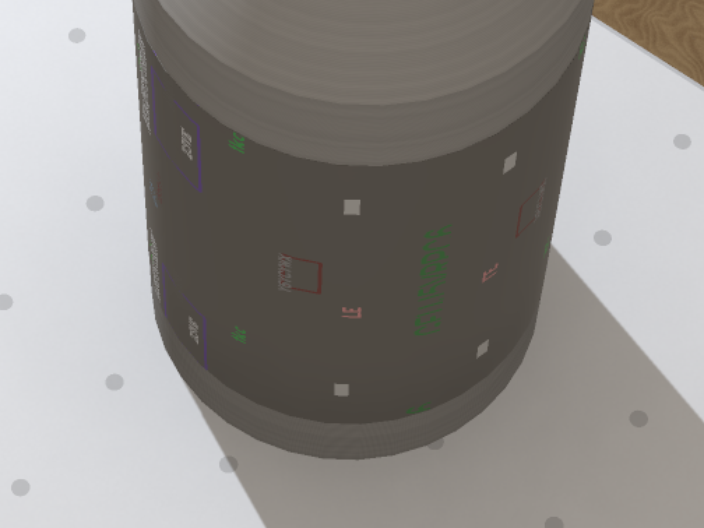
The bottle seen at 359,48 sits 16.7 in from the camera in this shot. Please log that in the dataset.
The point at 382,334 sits 19.4 in from the camera.
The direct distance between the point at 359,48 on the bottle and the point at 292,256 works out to 2.2 in.
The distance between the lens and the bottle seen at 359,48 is 16.7 in.
